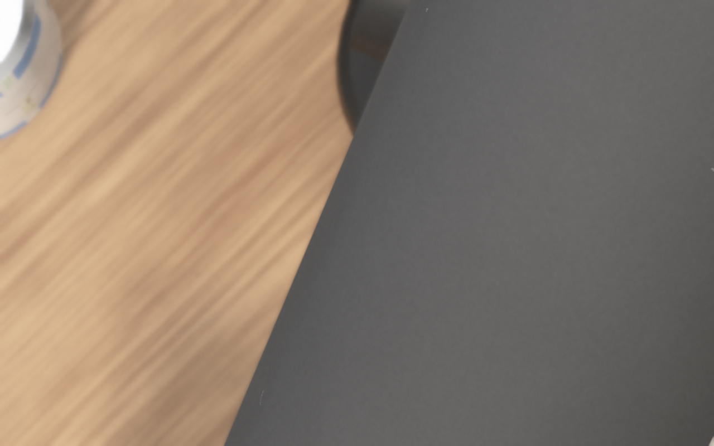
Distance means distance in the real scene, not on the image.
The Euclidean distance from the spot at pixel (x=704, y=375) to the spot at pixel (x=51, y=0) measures 57.6 centimetres.
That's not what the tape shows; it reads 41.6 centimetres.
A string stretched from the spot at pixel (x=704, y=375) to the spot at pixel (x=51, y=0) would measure 41.6 centimetres.
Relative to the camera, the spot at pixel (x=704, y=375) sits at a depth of 21.3 centimetres.
